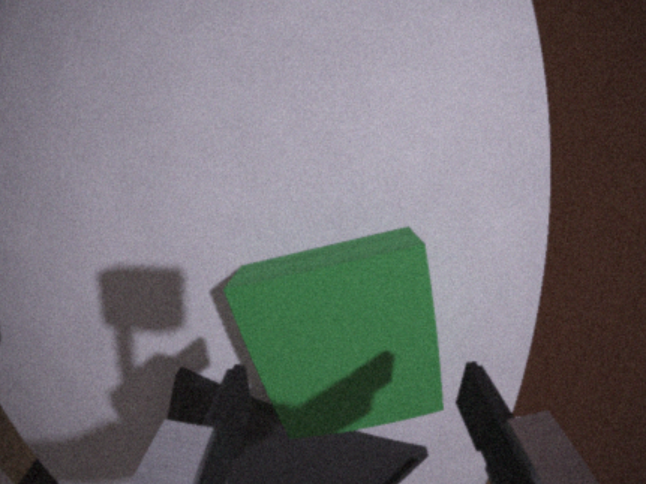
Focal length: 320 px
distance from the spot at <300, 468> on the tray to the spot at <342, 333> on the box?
18.6 centimeters.
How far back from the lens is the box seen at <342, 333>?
16.6 centimeters.
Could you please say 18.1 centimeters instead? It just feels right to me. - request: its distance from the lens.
16.6 centimeters.
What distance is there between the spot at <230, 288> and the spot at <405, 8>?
18.9 centimeters.
